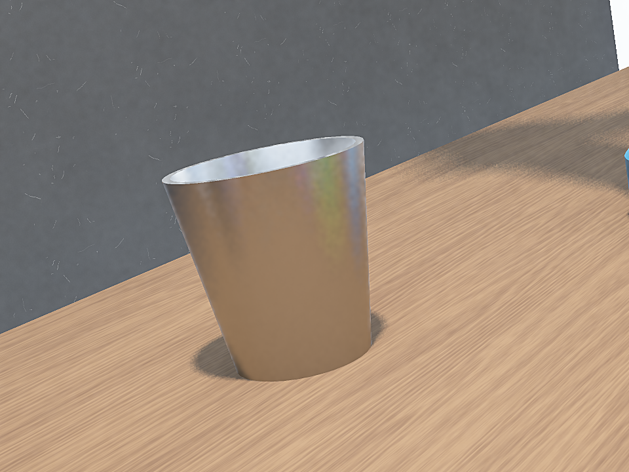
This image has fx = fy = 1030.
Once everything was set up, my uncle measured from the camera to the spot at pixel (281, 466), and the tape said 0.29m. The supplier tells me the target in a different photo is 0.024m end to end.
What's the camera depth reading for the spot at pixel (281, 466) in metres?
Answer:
The depth at the spot at pixel (281, 466) is 0.29m.
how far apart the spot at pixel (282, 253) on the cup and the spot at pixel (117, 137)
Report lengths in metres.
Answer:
The spot at pixel (282, 253) on the cup and the spot at pixel (117, 137) are 0.378m apart.
